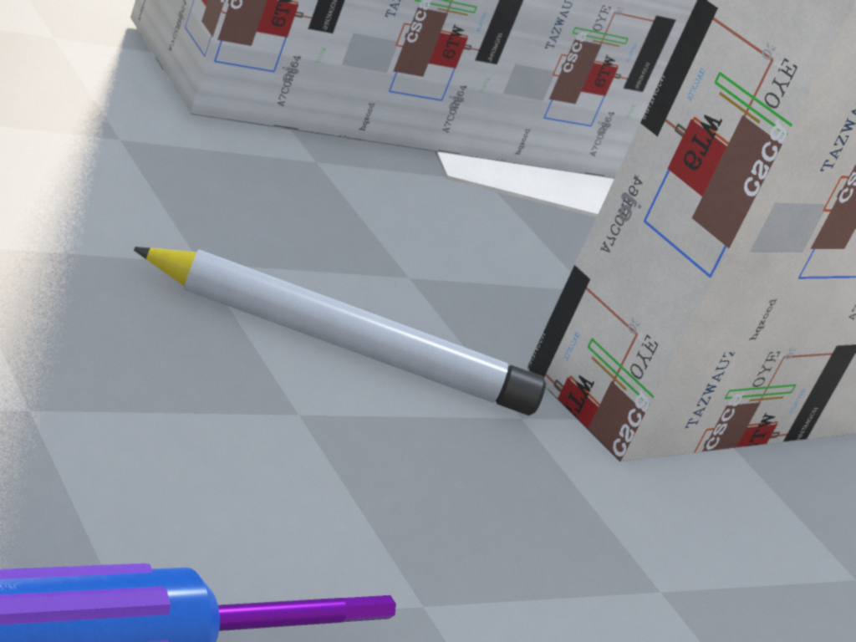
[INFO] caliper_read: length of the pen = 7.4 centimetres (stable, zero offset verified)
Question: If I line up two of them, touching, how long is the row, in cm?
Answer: 14.8

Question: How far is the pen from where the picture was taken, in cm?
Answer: 28.5

